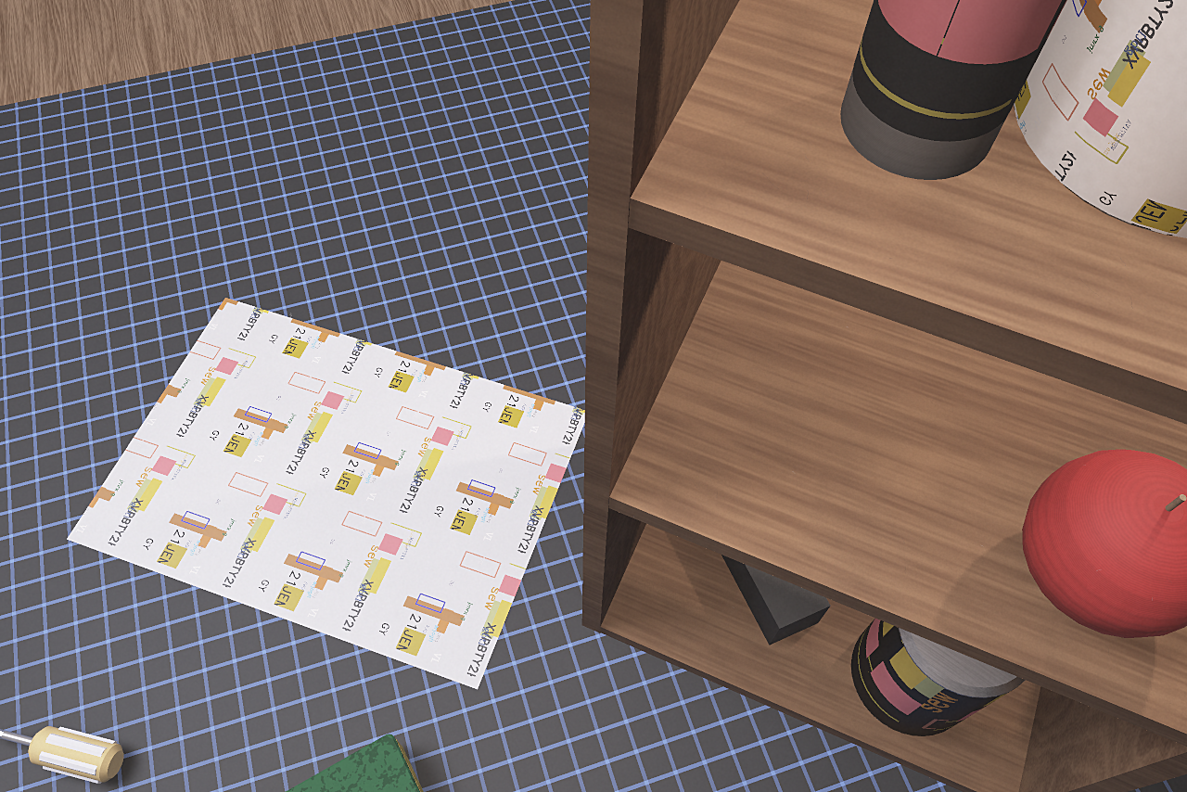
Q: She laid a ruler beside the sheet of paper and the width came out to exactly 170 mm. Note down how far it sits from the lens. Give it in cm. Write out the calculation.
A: True size = 17.0 cm (given)
Edge pixels: (276, 615), (375, 345)
Size in the image = sqrt((375 - 276)^2 + (615 - 345)^2) = 288 px
Focal length: about 980 px
Distance from the camera = focal length * true size / size in the image = 980 * 17.0 / 288 = 57.8 cm
